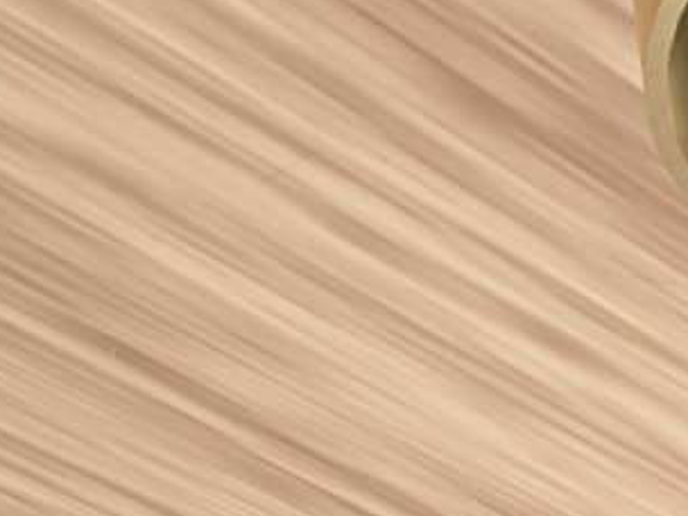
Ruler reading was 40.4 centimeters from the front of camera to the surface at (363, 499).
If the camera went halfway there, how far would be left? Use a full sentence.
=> Going by the figure you gave, it's 20.2 centimeters.
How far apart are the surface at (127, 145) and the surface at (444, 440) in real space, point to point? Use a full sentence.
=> The vector from the surface at (127, 145) to the surface at (444, 440) has a length of 11.5 centimeters.
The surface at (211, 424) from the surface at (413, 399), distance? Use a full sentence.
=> The vector from the surface at (211, 424) to the surface at (413, 399) has a length of 5.4 centimeters.
